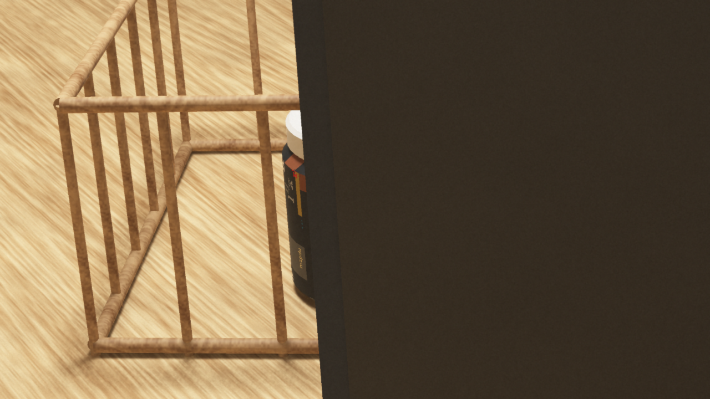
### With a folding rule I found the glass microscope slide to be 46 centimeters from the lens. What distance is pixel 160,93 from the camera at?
~106.8 centimeters

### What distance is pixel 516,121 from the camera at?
~50.1 centimeters

